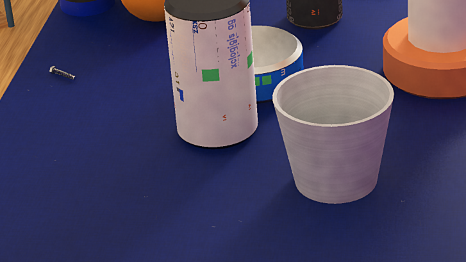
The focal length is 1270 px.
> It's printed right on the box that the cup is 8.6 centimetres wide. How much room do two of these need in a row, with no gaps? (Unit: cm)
It works out to 17.2 centimetres.
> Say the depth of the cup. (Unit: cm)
The depth is 99.3 centimetres.
